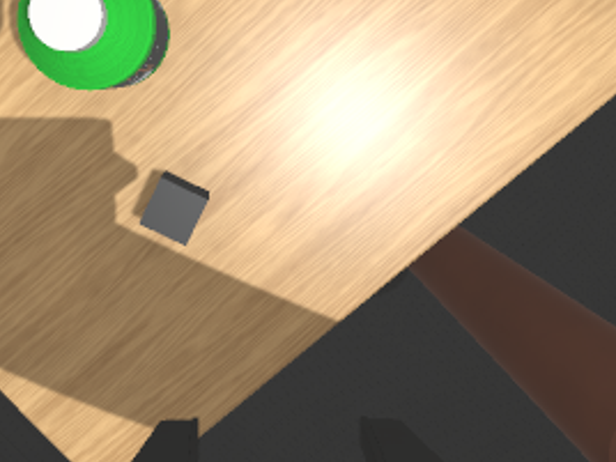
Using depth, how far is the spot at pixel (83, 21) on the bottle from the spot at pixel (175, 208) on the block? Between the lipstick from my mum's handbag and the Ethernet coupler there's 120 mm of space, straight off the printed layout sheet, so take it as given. Close to 146 mm.
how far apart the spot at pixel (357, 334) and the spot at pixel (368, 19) It's about 1088 mm.
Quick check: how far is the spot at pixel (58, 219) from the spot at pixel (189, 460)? Around 340 mm.
